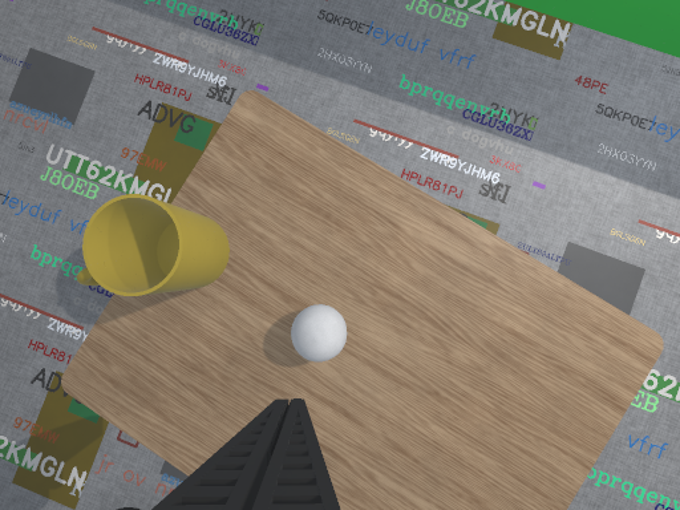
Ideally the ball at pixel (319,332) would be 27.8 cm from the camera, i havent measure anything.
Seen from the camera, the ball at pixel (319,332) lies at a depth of 31 cm.
